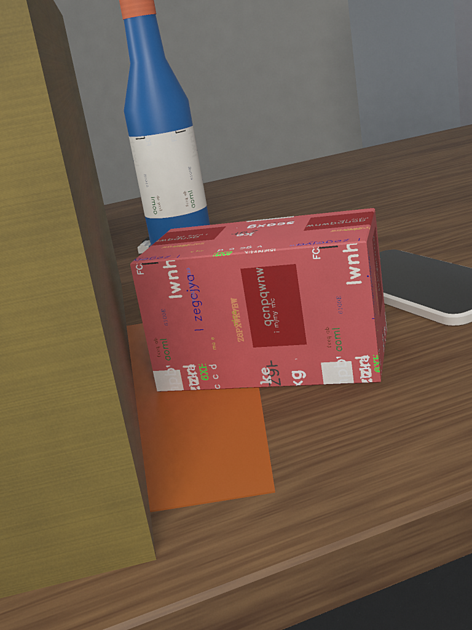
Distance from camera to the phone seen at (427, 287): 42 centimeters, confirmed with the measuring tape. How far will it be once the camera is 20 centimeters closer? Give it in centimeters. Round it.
22 centimeters
